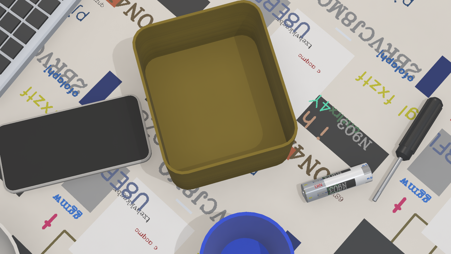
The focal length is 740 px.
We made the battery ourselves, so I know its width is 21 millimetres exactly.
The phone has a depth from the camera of 824 millimetres.
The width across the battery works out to 21 millimetres.
